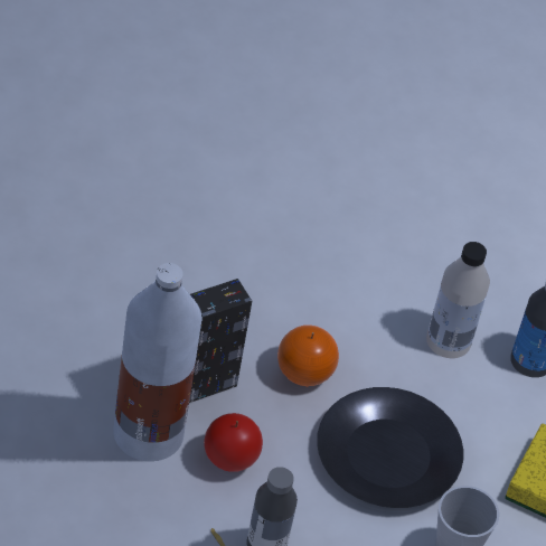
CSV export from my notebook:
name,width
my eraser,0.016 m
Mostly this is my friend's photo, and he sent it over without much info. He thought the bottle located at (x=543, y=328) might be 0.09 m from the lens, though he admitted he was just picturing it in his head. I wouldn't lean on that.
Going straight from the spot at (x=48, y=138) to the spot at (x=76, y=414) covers 0.47 m.
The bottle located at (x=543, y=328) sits 2.99 m from the camera.
